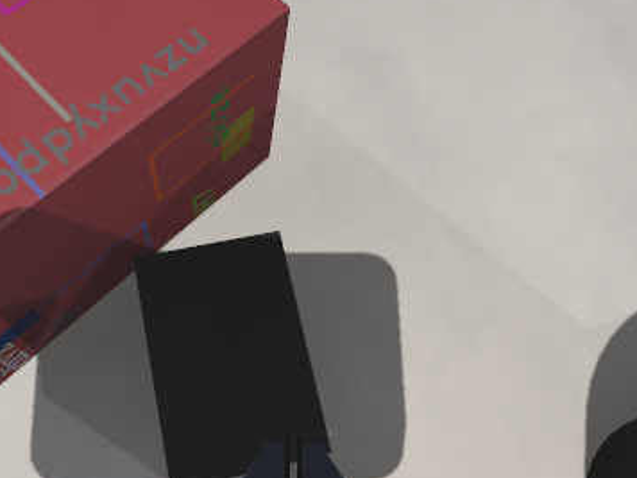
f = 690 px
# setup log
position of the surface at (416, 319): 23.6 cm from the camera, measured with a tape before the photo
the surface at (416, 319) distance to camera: 23.6 cm.
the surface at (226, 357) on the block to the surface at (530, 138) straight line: 15.1 cm.
